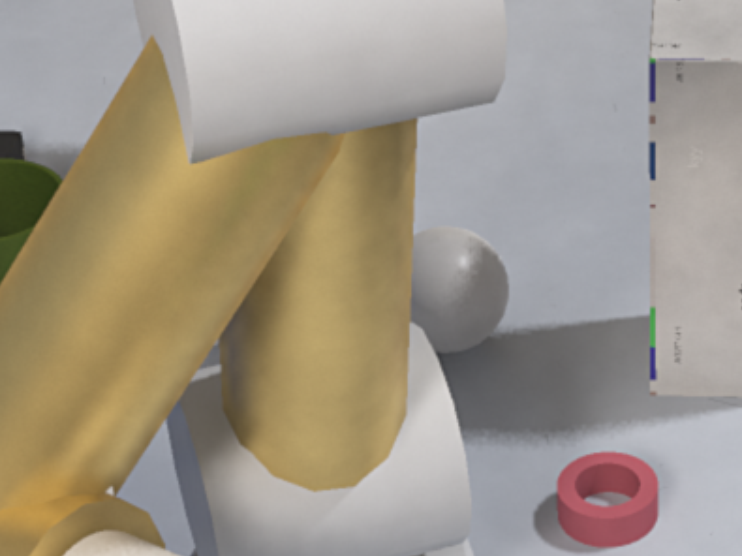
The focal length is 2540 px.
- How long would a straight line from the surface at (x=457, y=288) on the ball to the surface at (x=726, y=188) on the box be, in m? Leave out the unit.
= 0.16
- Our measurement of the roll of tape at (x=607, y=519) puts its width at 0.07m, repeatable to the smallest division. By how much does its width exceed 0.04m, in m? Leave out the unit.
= 0.03
